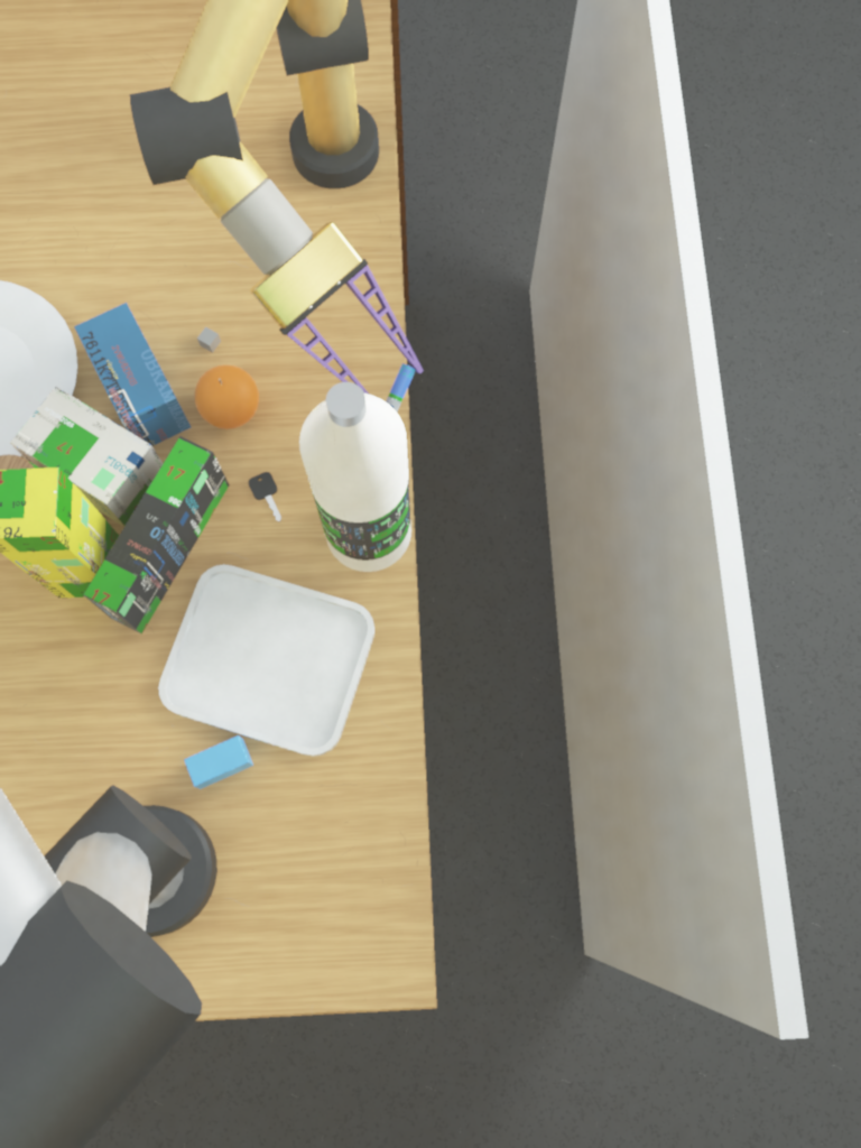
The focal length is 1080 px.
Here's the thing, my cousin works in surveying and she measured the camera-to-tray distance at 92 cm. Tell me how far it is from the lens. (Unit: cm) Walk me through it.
Distance ≈ 92.0 cm (your figure)
There's nothing to calculate: the depth is 92.0 cm.
